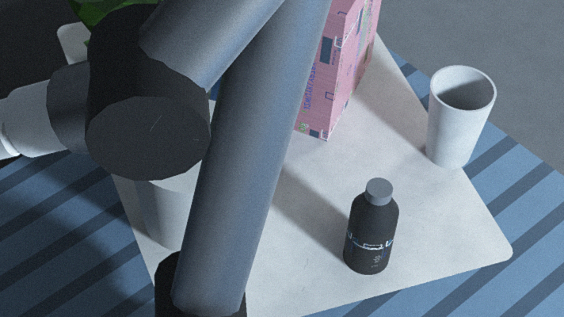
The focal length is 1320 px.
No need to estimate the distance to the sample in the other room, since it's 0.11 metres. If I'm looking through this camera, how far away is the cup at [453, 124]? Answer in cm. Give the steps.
Physical size: about 7.0 cm
Edge pixels: (428, 115), (485, 119)
Size in pixels = sqrt((485 - 428)^2 + (119 - 115)^2) = 57 px
Depth = focal length * physical size / size in pixels = 1320 * 7.0 / 57 = 162.1 cm
